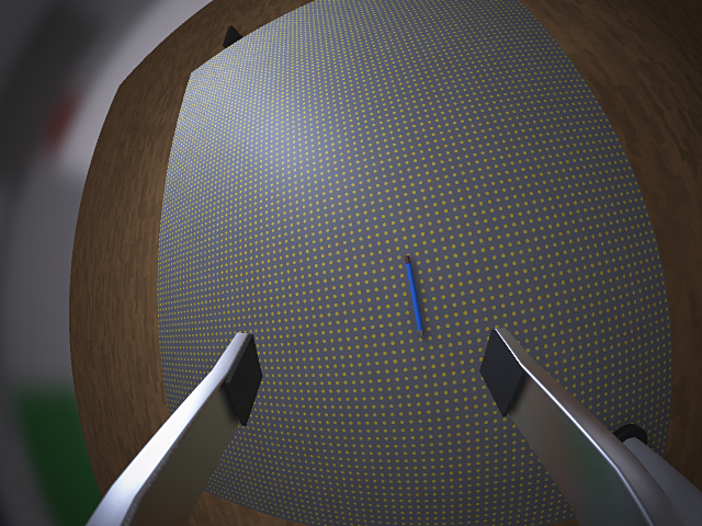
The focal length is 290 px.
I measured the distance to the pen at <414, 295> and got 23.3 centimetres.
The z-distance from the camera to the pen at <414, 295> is 23.3 centimetres.
